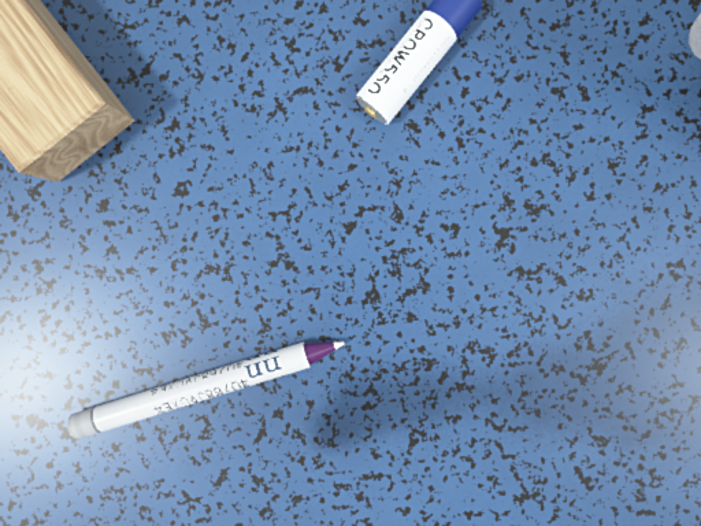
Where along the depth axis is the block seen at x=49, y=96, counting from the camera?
19.4 cm.
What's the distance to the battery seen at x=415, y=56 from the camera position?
20.6 cm.
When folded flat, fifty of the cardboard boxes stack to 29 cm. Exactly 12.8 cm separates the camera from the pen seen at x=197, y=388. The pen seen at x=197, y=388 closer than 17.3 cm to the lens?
Yes.
